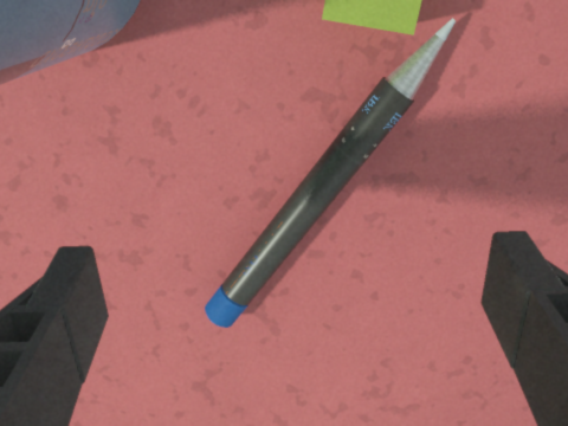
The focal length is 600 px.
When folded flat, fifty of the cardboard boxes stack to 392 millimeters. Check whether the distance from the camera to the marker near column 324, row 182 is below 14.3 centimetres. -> No
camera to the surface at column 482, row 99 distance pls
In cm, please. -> 17.8
